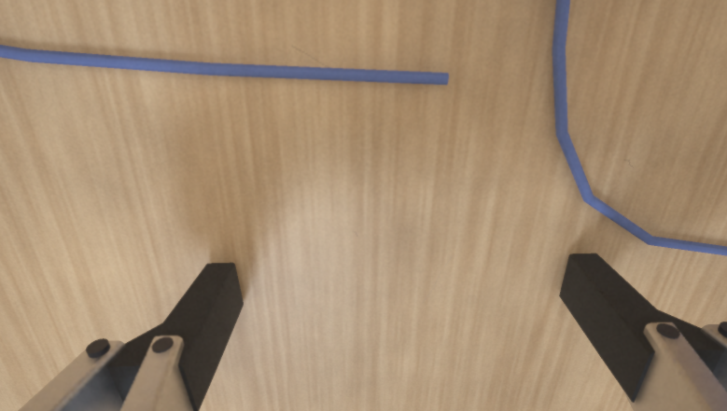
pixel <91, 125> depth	109 millimeters
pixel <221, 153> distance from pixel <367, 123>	42 millimeters
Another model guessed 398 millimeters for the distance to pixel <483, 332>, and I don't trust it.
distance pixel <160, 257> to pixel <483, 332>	114 millimeters
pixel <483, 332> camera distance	142 millimeters
